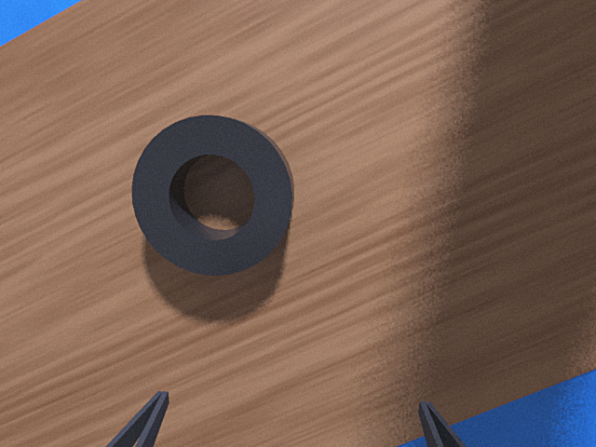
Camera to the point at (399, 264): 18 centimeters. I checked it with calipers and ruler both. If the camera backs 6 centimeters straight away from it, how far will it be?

24 centimeters

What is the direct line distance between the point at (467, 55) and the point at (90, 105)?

14.8 centimeters

